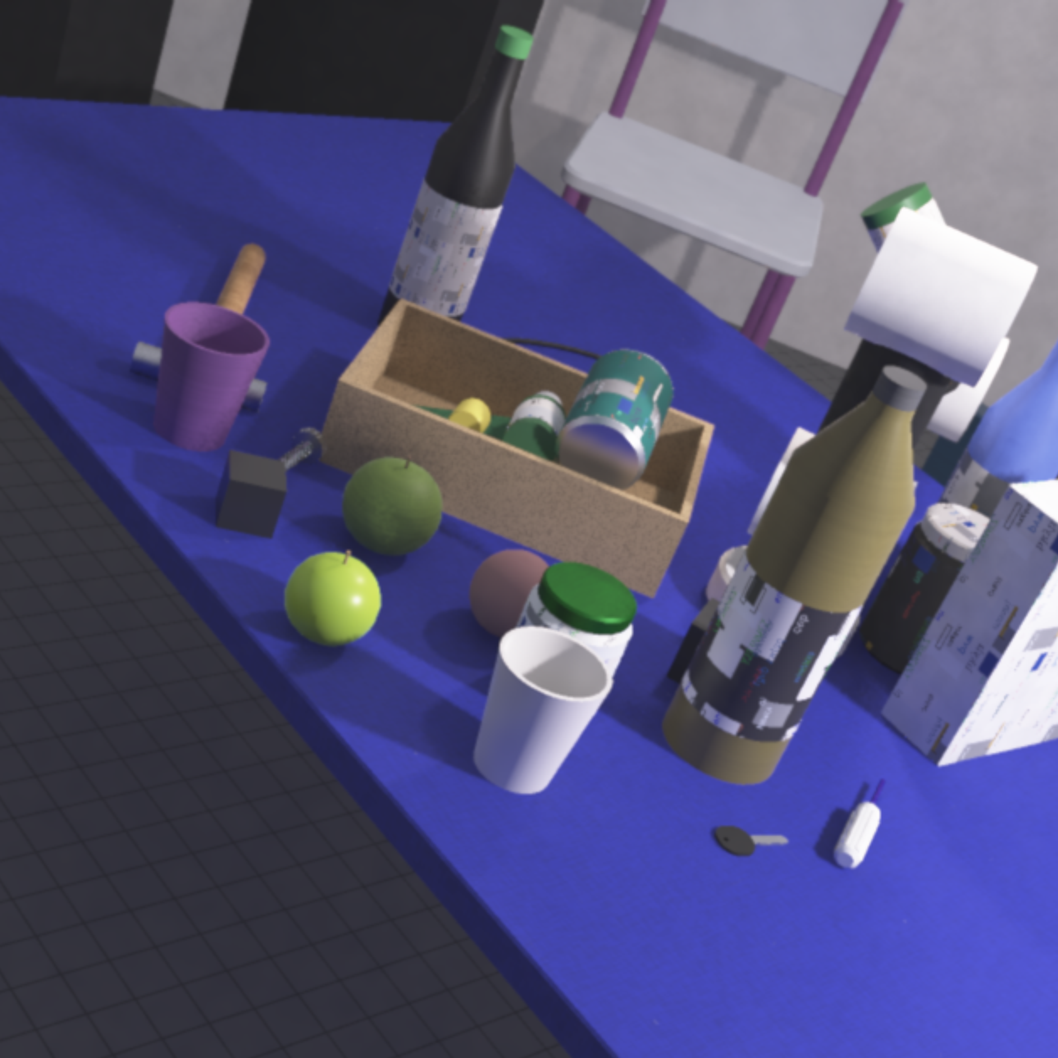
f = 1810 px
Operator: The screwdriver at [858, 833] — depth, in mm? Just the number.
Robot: 1257
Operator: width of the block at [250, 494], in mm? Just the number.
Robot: 47
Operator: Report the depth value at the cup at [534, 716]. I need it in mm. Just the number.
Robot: 1157
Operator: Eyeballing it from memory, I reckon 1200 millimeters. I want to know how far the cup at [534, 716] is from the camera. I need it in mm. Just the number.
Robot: 1157
